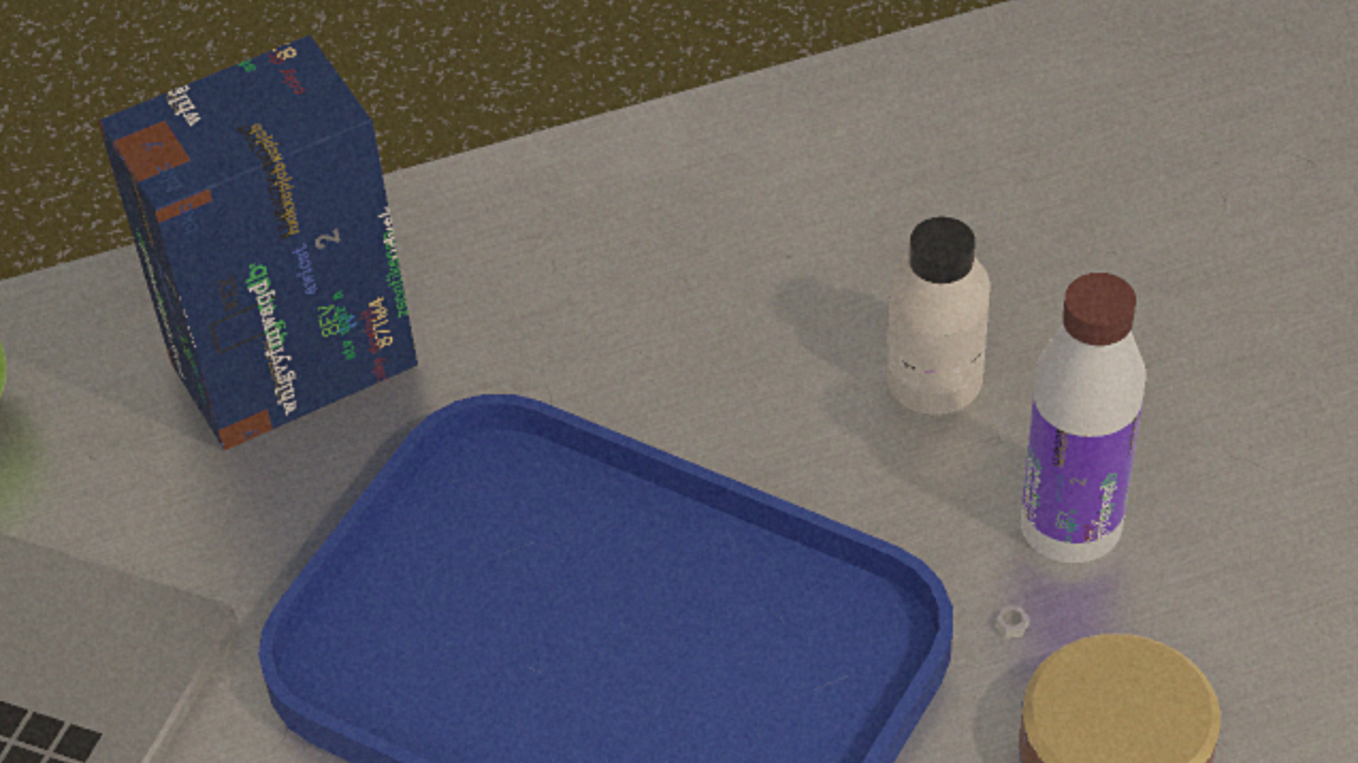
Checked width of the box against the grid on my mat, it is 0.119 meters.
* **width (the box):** 0.119 meters
